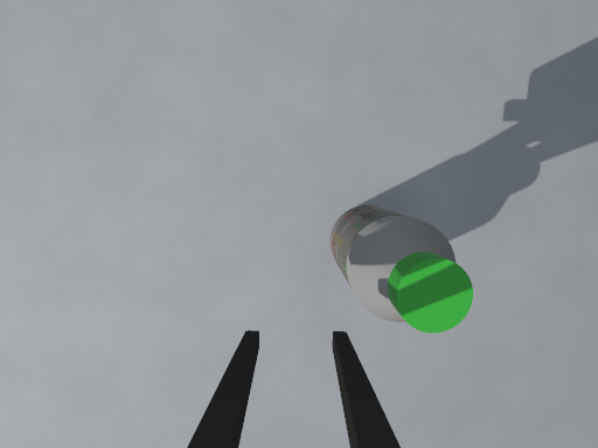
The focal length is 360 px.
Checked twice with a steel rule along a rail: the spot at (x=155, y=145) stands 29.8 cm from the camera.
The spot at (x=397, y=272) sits 17.2 cm from the camera.
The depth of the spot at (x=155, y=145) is 29.8 cm.
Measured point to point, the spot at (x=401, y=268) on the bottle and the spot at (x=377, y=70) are 19.4 cm apart.
